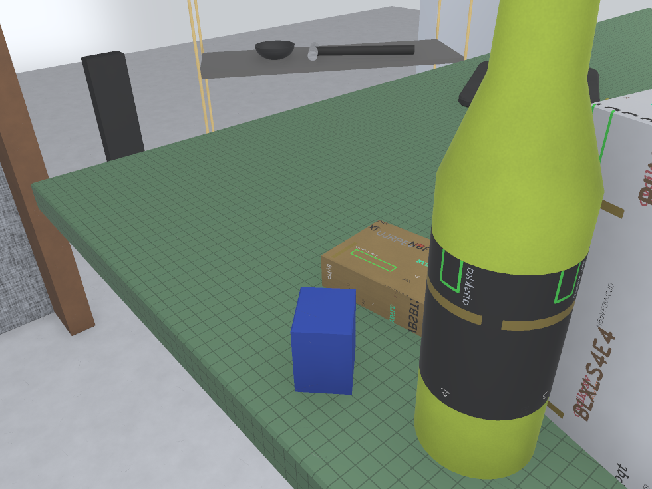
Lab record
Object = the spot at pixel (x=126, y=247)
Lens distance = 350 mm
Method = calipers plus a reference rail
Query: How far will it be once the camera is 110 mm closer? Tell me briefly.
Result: It works out to 240 mm.
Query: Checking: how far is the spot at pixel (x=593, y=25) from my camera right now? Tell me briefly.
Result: 136 mm from the camera.
